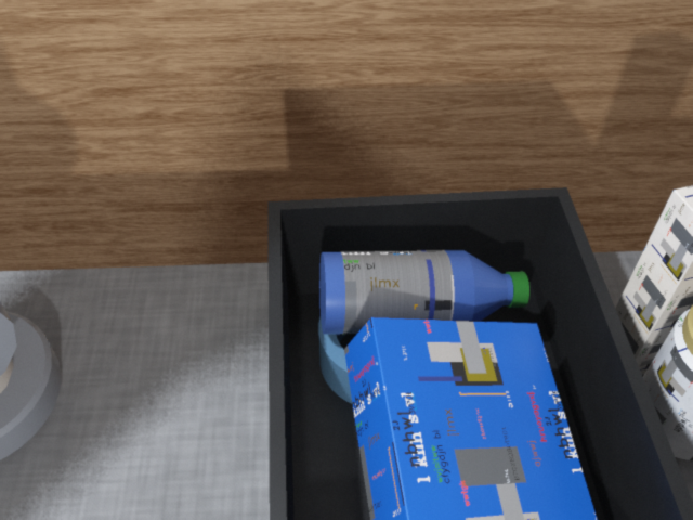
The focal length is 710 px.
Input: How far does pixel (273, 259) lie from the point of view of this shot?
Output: 0.563 m.
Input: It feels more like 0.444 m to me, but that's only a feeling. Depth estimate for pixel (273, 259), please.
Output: 0.563 m.
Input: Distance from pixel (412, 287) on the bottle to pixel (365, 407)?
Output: 0.104 m.
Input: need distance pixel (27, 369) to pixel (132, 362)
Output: 0.087 m.
